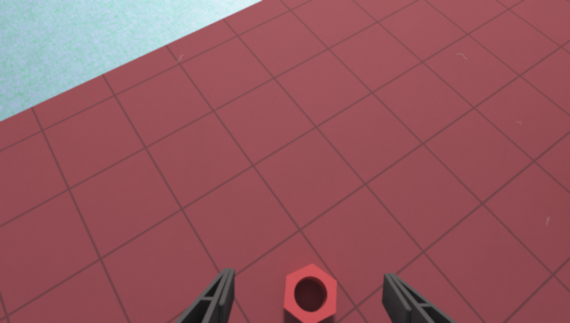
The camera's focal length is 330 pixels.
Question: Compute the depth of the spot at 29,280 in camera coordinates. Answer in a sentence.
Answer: The spot at 29,280 has a depth from the camera of 18.1cm.

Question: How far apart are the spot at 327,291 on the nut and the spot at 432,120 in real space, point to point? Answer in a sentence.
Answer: Measured point to point, the spot at 327,291 on the nut and the spot at 432,120 are 13.7cm apart.

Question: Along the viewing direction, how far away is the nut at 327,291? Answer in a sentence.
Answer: The distance from the camera to the nut at 327,291 is 16.8cm.

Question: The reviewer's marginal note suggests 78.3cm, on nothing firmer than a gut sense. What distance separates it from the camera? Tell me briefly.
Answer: The camera is separated from the nut at 327,291 by 16.8cm.

